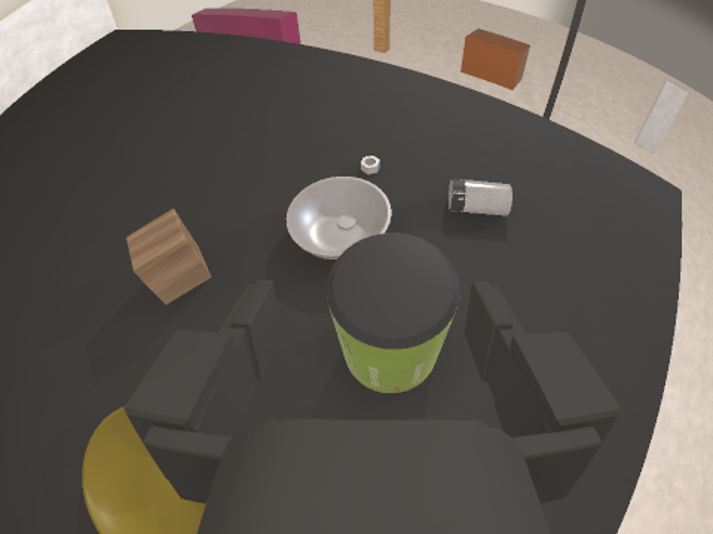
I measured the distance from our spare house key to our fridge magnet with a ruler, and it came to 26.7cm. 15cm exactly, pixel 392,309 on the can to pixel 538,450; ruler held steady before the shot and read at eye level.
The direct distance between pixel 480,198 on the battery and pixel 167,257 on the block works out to 34cm.
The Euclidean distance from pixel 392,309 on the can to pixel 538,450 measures 15cm.
